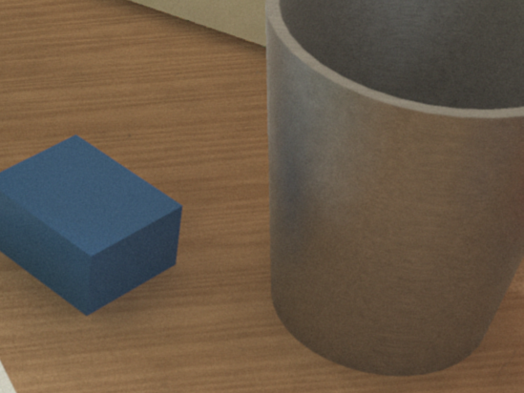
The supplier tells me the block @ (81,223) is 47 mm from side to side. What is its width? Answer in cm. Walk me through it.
True size = 4.7 cm (given)
So the width is 4.7 cm.
